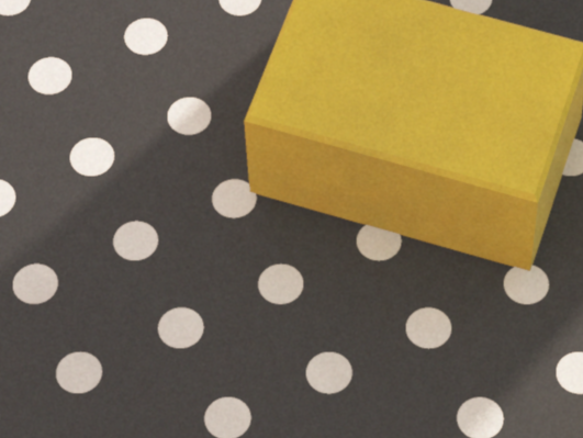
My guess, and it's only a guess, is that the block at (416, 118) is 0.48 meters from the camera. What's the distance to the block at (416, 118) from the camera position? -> Depth: 0.575 meters.
